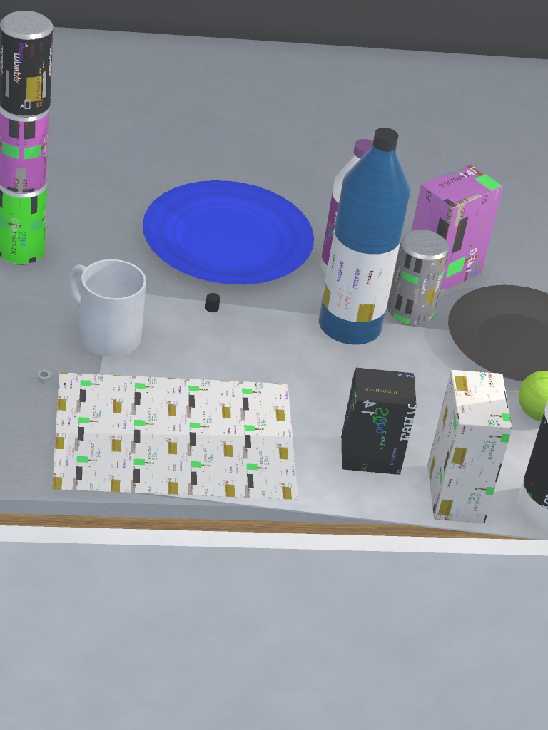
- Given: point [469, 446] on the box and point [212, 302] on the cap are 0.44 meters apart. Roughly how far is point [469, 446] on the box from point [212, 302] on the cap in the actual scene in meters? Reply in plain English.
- The segment joining point [469, 446] on the box and point [212, 302] on the cap has a length of 0.44 meters.
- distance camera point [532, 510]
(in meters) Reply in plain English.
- Along the camera's viewing axis, point [532, 510] is 1.87 meters out.
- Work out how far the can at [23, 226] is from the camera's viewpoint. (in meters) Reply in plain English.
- Measured from the camera, the can at [23, 226] is 2.09 meters away.
